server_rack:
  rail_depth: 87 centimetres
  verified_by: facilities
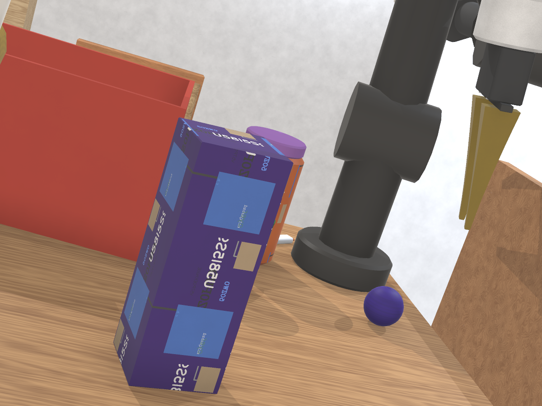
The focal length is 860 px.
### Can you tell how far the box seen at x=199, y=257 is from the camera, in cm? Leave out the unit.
63.5

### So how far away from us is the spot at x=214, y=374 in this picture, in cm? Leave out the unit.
67.6

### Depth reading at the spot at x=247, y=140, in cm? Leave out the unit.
65.9

